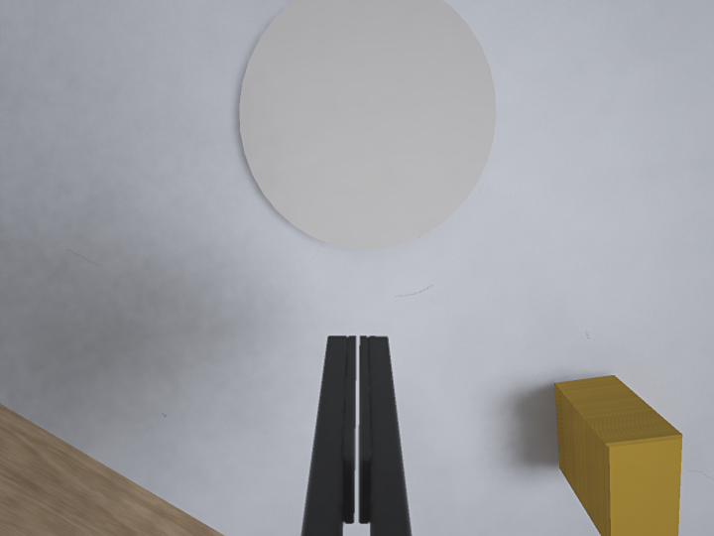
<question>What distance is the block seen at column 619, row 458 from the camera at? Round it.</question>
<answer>about 5 inches</answer>
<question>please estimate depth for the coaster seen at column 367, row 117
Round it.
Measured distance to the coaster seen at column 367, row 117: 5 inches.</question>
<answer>5 inches</answer>
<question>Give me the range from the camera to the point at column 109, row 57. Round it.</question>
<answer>about 5 inches</answer>
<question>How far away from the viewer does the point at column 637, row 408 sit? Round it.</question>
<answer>about 5 inches</answer>
